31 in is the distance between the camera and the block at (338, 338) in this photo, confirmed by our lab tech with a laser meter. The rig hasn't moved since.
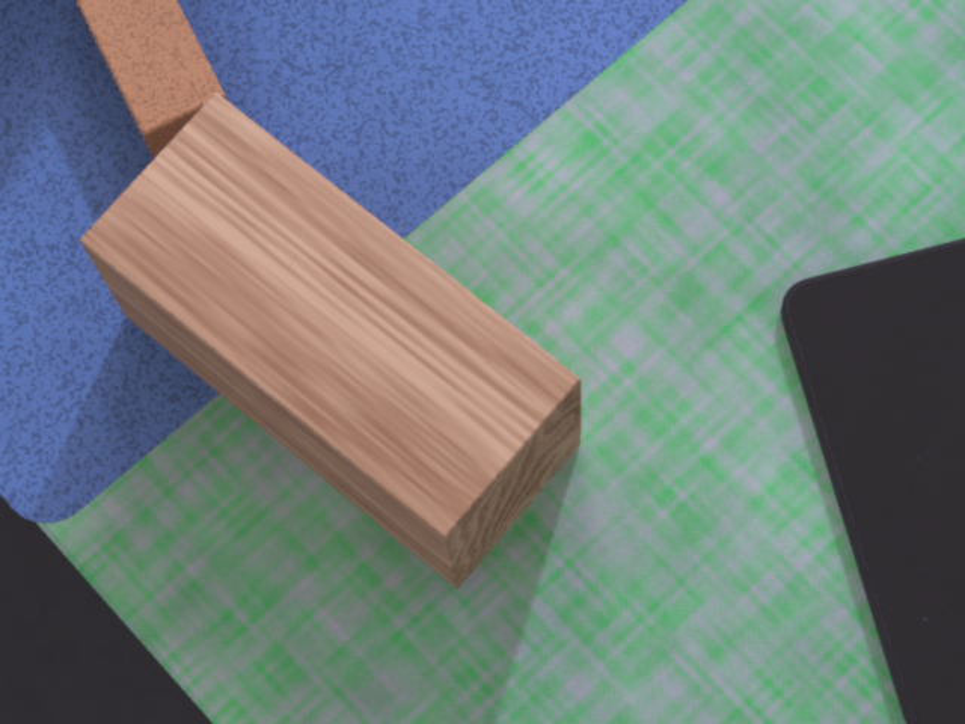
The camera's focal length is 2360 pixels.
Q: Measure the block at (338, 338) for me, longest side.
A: 7 in
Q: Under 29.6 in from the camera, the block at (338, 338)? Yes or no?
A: no
